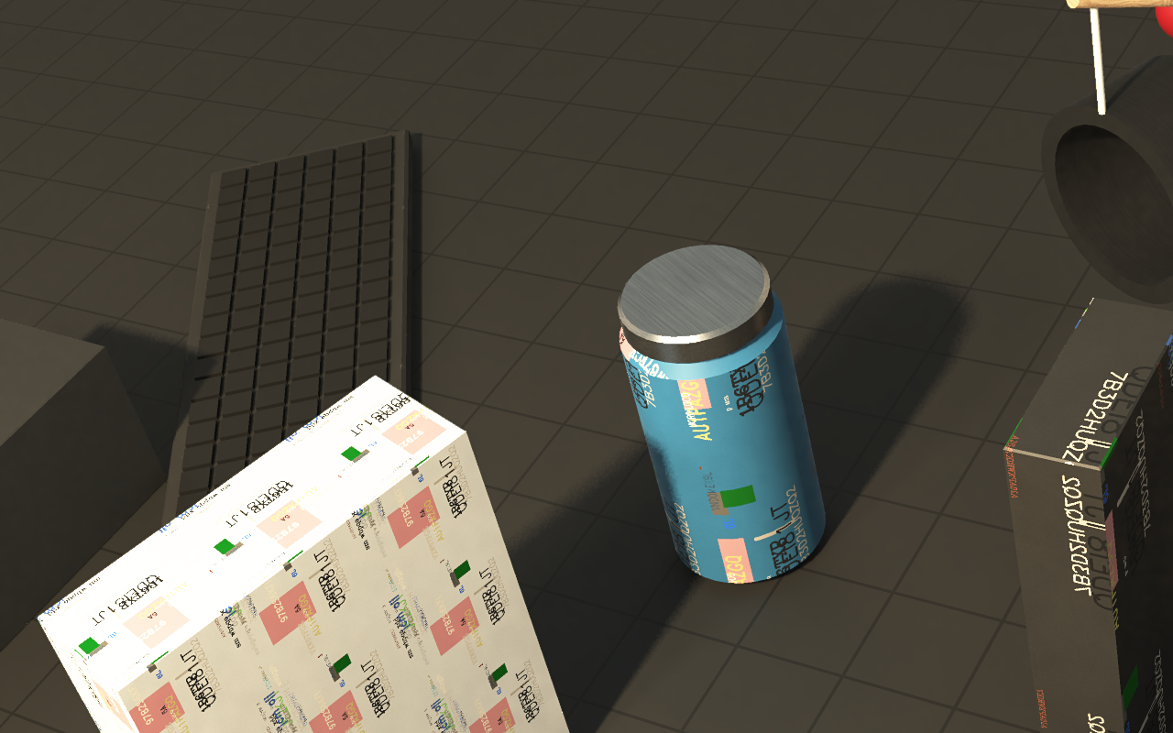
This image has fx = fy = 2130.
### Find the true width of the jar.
Approximately 71 mm.

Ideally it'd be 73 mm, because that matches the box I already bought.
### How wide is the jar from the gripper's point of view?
Approximately 71 mm.

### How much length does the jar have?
Approximately 159 mm.

